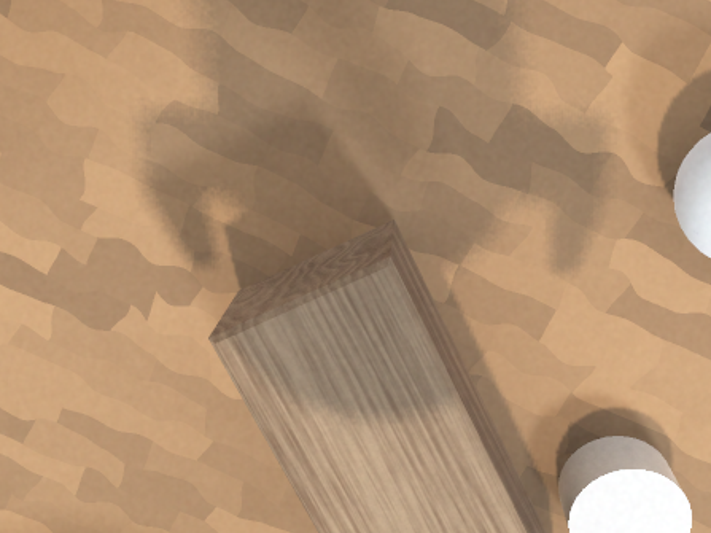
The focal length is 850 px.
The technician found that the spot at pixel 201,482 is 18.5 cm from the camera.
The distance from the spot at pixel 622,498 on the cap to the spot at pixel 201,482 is 8.8 cm.
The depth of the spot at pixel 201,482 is 18.5 cm.
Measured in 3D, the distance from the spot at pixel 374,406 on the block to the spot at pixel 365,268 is 2.5 cm.
